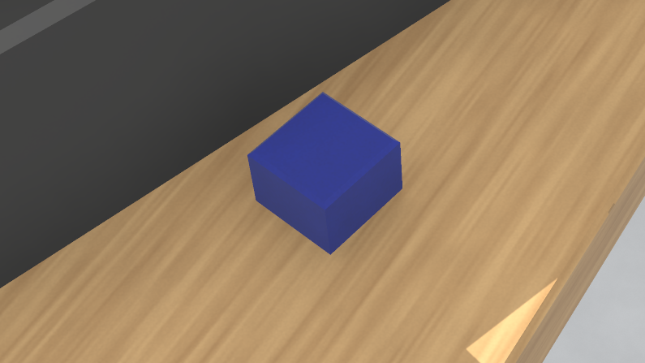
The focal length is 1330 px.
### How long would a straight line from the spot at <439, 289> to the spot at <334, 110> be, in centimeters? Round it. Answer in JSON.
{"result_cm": 6}

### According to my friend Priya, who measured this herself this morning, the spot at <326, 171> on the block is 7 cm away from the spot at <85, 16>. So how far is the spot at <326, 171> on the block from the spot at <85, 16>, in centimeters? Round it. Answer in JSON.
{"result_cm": 7}

